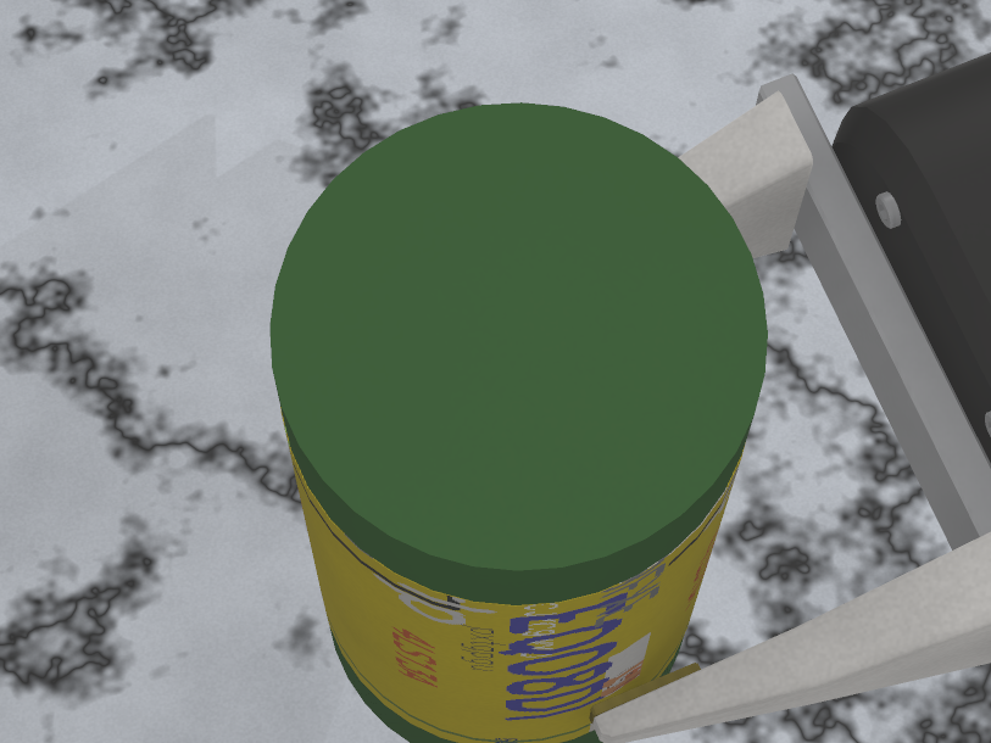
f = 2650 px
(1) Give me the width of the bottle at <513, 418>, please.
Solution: 2.1 in
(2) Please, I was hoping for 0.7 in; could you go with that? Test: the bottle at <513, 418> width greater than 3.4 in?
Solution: no
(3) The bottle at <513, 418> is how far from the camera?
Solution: 11.3 in
